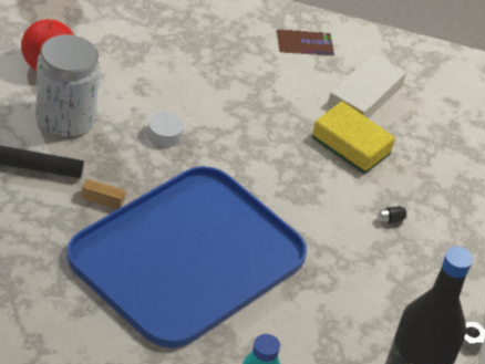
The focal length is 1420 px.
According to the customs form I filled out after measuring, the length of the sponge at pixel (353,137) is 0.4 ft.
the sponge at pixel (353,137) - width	0.3 ft
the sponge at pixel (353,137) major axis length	0.4 ft
